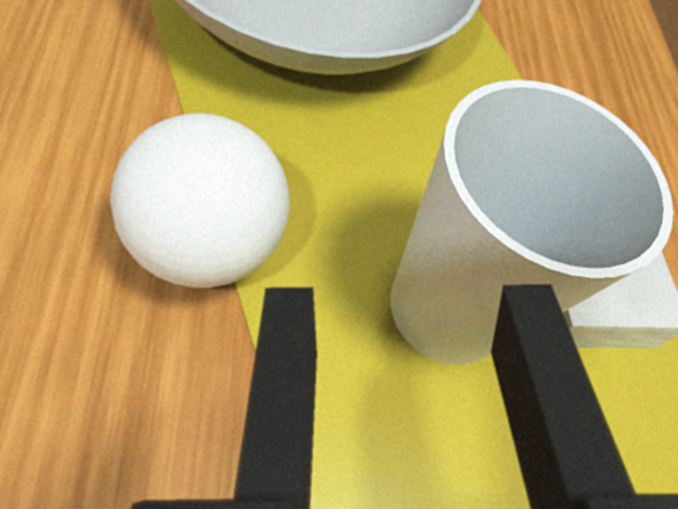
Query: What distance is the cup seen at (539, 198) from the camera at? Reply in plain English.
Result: Estimated at 9.7 in.
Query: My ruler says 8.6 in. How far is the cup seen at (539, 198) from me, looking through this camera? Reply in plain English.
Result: 8.6 in.
